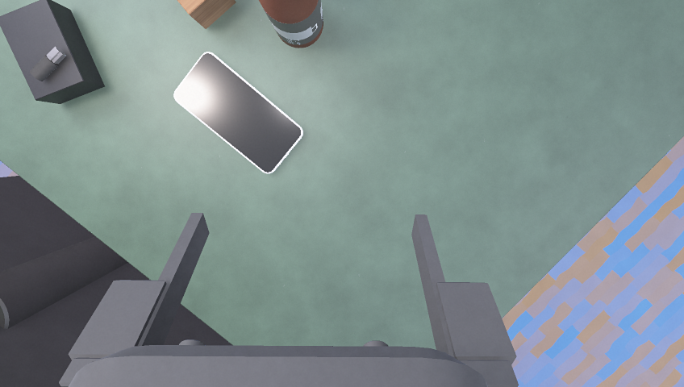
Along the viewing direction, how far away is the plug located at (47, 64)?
40.2 centimeters.
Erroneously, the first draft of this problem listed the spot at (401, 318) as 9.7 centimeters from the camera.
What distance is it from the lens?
49.9 centimeters.
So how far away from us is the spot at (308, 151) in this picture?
46.7 centimeters.
